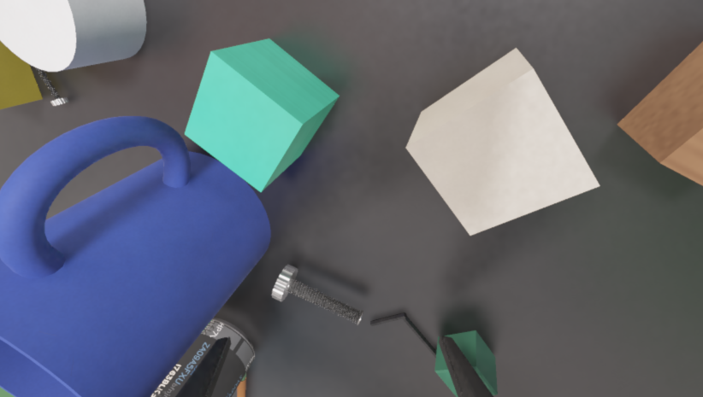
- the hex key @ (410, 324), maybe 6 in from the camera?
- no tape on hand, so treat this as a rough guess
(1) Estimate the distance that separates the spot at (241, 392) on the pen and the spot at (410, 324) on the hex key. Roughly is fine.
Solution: Around 8 in.
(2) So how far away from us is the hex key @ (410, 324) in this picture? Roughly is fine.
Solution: I'd say 7 in.
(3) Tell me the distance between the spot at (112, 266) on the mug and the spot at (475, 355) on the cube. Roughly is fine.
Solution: My estimate is 6 in.
